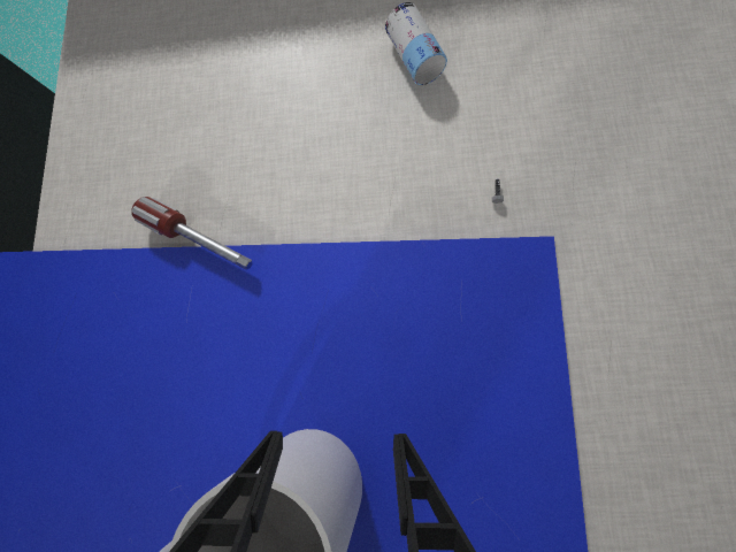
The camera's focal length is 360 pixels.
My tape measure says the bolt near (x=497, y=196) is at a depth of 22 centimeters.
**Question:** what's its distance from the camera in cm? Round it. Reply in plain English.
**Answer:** The camera is 22 centimeters from the bolt near (x=497, y=196).

